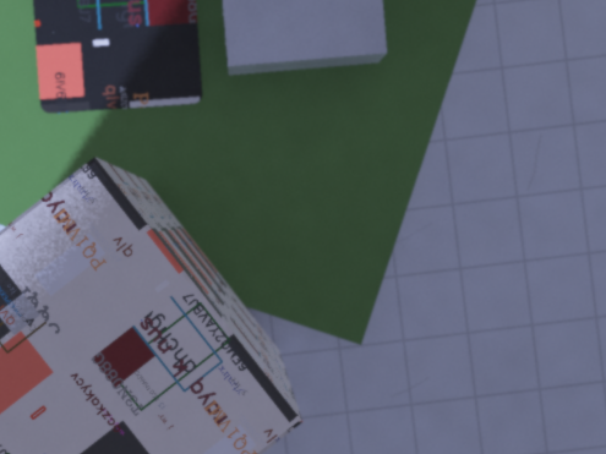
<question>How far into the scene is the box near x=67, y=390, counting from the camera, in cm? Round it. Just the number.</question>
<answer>34</answer>
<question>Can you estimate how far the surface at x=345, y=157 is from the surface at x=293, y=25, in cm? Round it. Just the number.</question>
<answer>5</answer>
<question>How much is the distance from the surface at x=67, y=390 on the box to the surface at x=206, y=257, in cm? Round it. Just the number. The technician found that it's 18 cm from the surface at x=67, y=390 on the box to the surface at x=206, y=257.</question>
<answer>18</answer>
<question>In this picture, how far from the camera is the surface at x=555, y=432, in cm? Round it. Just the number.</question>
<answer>50</answer>
